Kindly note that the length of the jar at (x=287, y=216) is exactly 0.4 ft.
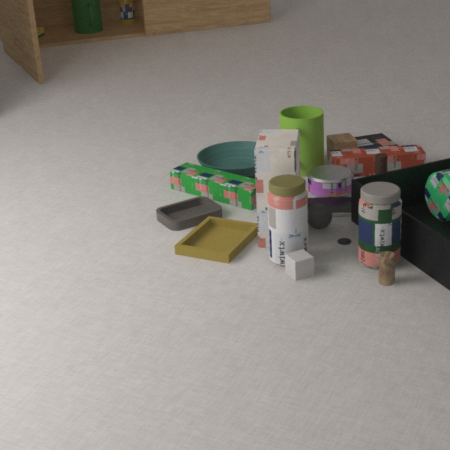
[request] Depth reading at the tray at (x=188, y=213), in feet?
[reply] About 5.3 ft.
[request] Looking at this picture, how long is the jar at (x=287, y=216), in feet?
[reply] 0.4 ft.
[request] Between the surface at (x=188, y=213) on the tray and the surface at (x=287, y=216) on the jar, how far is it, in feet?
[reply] About 1 ft.
